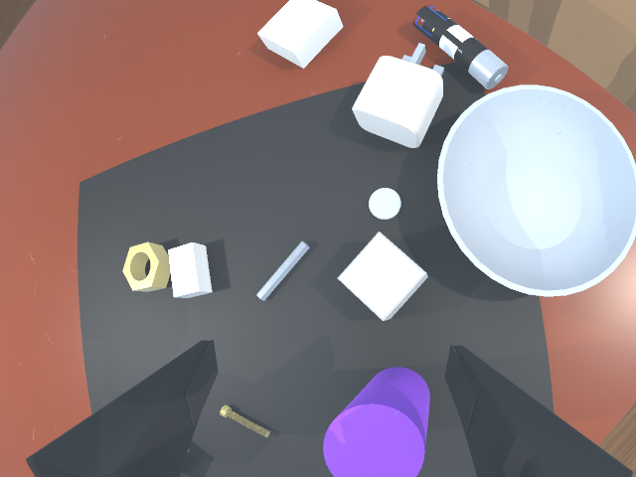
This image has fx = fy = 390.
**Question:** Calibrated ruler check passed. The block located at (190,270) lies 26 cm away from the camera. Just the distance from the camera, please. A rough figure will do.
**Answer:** Measured from the camera, the block located at (190,270) is 26 cm away.

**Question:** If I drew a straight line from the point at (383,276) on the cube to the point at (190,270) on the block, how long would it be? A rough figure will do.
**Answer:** Straight-line distance, the point at (383,276) on the cube to the point at (190,270) on the block: 14 cm.

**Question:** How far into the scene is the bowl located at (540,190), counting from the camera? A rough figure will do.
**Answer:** In camera coordinates, the bowl located at (540,190) has a depth of 21 cm.

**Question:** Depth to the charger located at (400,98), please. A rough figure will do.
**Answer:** The camera depth at the charger located at (400,98) is 22 cm.

